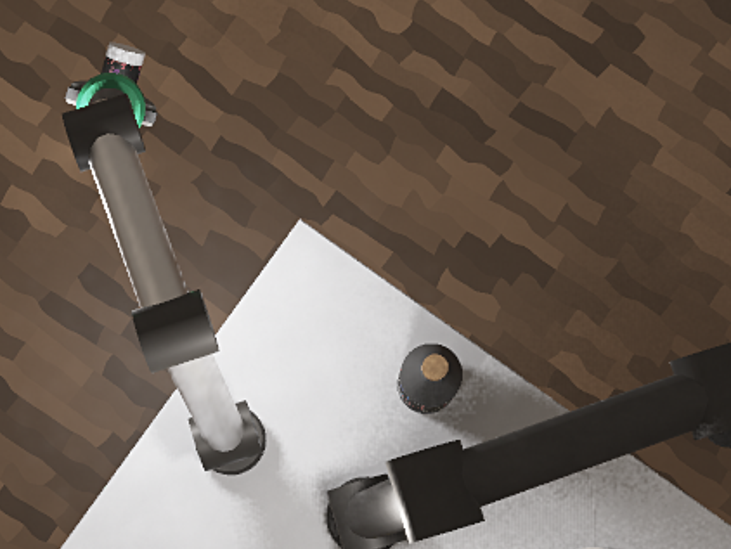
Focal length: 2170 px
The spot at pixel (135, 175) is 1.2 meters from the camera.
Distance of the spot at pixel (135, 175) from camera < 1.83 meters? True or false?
True

